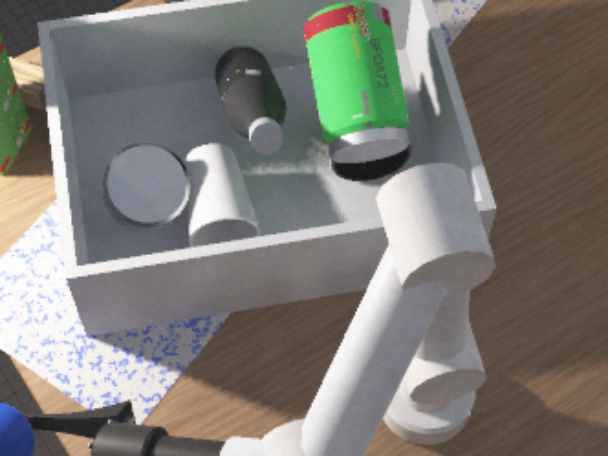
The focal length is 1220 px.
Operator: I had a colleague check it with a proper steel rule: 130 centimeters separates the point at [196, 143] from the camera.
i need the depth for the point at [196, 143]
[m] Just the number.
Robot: 1.3
